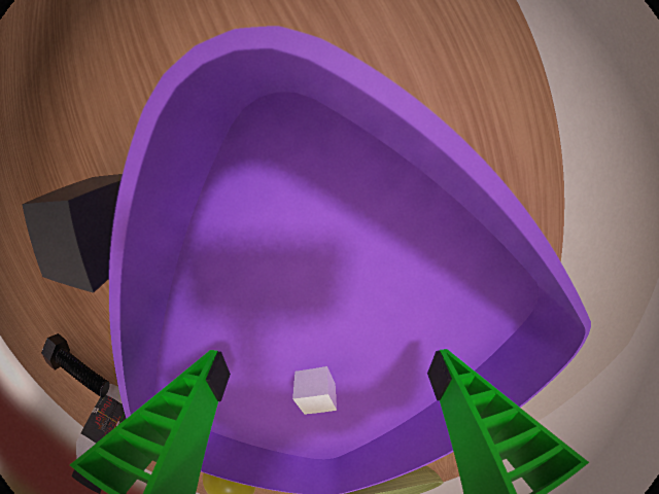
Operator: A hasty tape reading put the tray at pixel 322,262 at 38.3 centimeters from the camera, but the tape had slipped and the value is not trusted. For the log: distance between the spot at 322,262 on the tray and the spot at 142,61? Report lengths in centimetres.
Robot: Approximately 11.7 centimeters
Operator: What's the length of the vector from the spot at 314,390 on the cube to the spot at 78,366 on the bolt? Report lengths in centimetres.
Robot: Approximately 22.5 centimeters
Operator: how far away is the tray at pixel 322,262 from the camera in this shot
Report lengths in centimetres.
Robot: Approximately 9.8 centimeters
